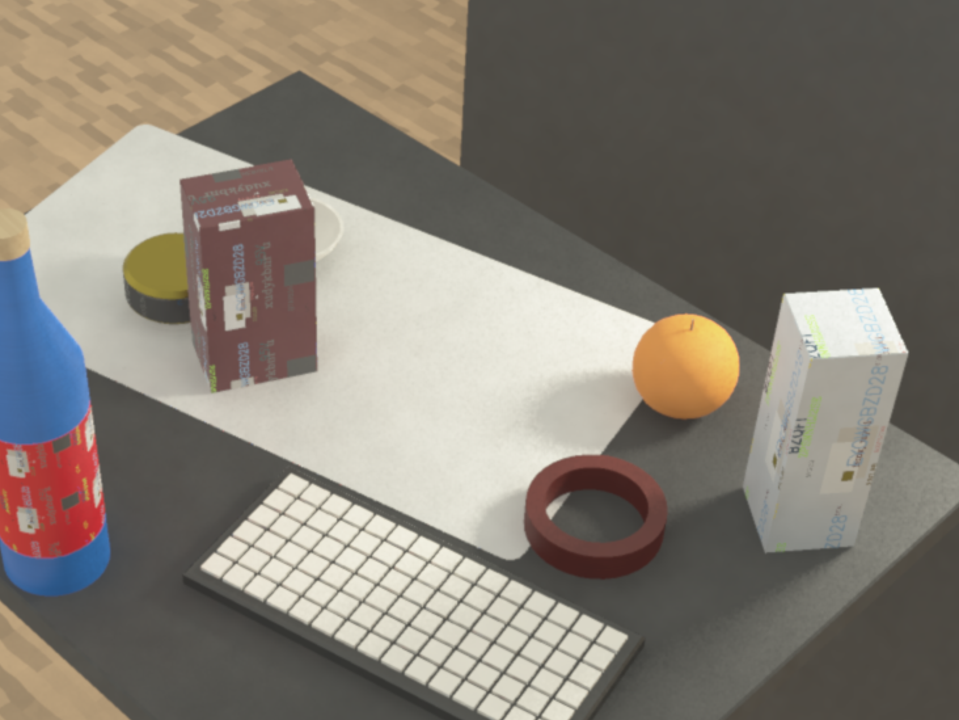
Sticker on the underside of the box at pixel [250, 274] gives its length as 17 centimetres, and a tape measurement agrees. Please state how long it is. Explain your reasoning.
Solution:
Real span = 17.0 cm (your figure)
Answer: 17.0 cm
